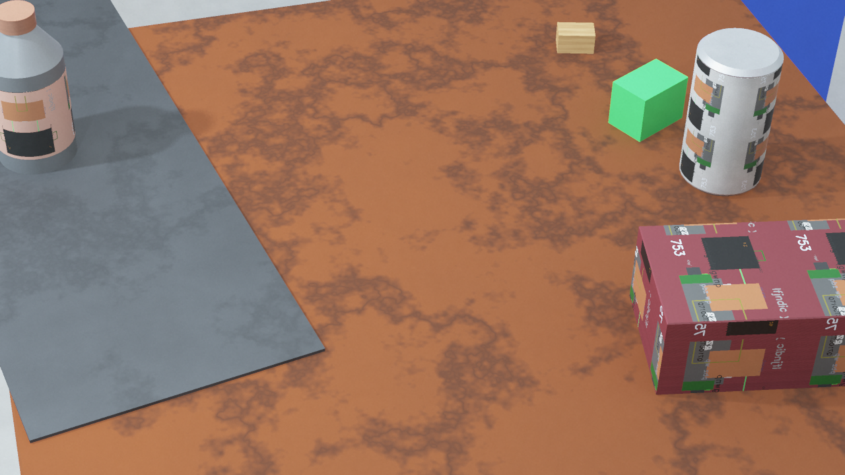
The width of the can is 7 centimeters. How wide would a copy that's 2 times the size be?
That would be 14 centimeters.

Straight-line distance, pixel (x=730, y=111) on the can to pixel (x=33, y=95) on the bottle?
It comes to 58 centimeters.

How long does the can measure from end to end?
15 centimeters end to end.

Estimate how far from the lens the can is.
The camera is 134 centimeters from the can.

